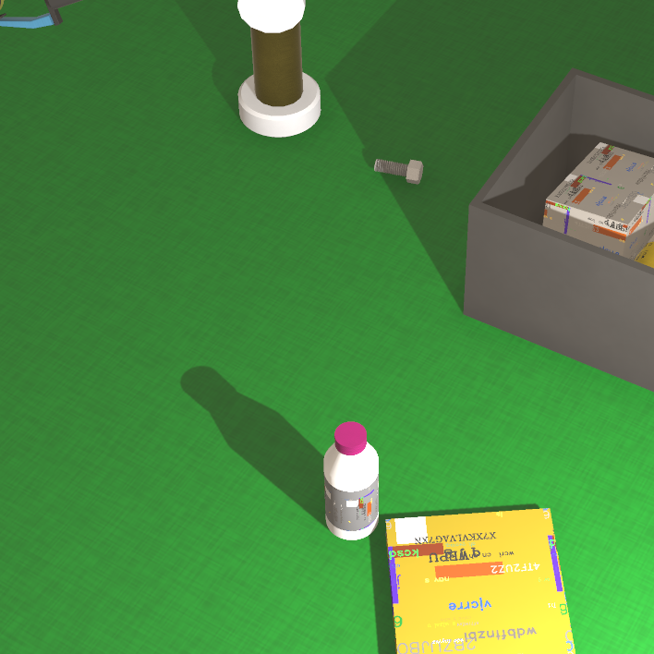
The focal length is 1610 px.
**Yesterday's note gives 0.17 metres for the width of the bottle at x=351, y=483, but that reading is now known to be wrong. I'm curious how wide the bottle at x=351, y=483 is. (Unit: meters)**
0.05

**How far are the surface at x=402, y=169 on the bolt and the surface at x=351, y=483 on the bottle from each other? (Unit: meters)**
0.52

